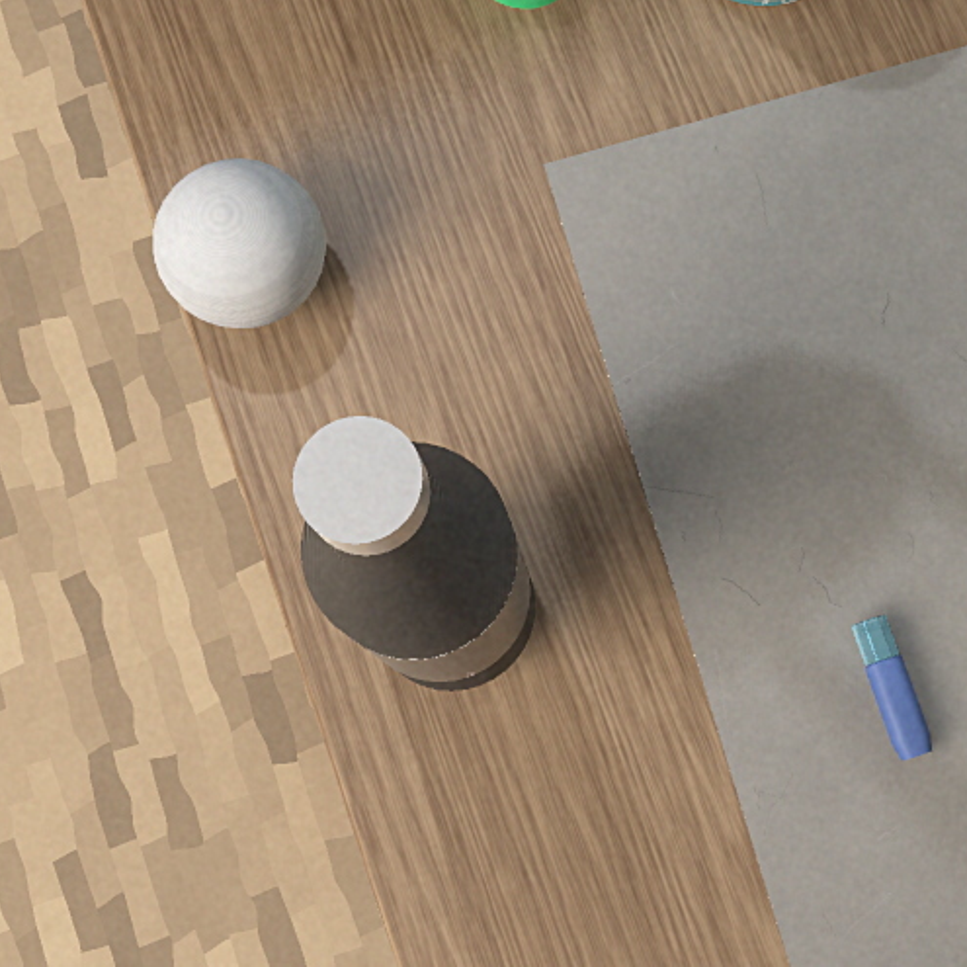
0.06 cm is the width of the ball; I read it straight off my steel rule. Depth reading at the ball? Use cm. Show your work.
0.06 cm can't be right, so I'll go by the picture.
Real span ≈ 6.0 cm
Edges: (153, 243), (325, 243)
Apparent span = 325 - 153 = 172 px
Focal length ≈ 1710 px
Distance from the camera = focal length * real span / apparent span = 1710 * 6.0 / 172 = 59.7 cm
